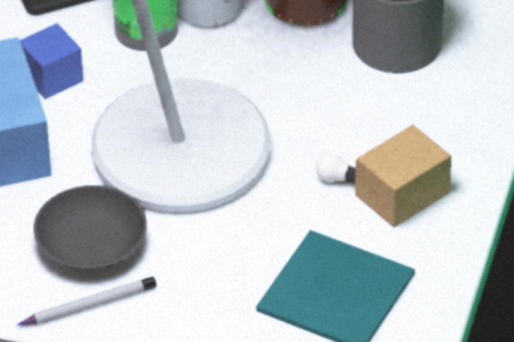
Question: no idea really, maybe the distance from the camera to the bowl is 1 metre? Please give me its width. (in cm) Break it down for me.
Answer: Depth ≈ 256.4 cm
Opposite edges: (33, 227), (147, 227)
Span in pixels = 147 − 33 = 114 px
Focal length ≈ 3100 px
Physical span = depth × span in pixels ÷ focal length = 256.4 × 114 ÷ 3100 = 9.4 cm
